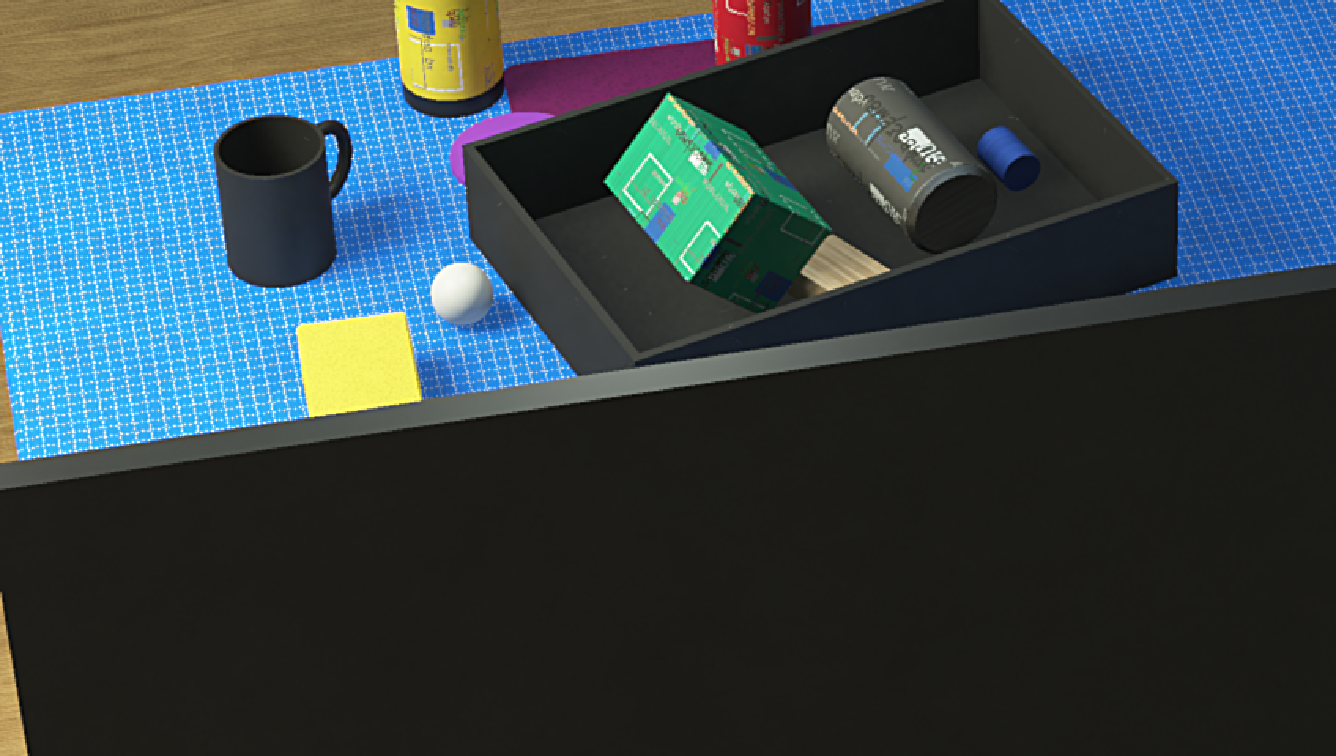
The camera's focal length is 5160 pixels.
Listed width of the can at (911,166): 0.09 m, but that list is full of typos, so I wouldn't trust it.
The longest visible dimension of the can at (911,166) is 0.13 m.
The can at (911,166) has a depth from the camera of 3.3 m.
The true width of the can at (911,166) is 0.06 m.
